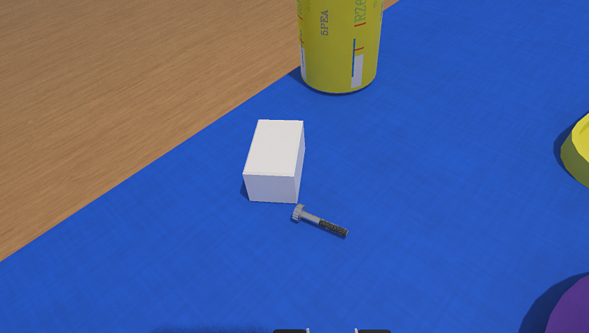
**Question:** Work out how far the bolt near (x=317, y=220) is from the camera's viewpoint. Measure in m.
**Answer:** Approx. 0.231 m.

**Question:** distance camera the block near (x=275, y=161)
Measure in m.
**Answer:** Approx. 0.237 m.

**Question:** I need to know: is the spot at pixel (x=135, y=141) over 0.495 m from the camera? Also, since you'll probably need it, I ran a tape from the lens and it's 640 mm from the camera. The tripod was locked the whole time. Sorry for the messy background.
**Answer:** Yes.

